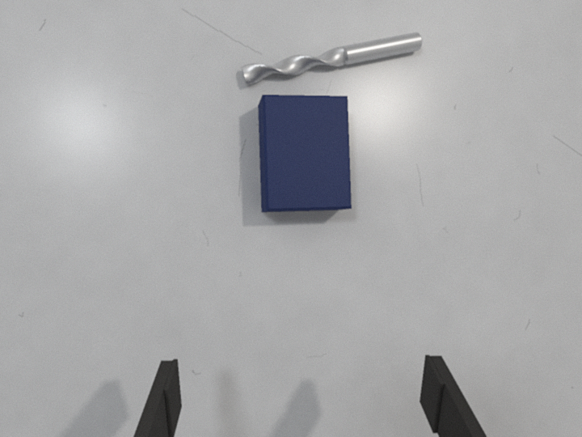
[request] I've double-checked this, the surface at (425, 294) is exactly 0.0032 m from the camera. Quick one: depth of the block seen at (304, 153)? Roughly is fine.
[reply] 0.21 m.
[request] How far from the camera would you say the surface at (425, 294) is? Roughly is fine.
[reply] Roughly 0.24 m. The 0.0032 m figure must have the wrong number or unit.
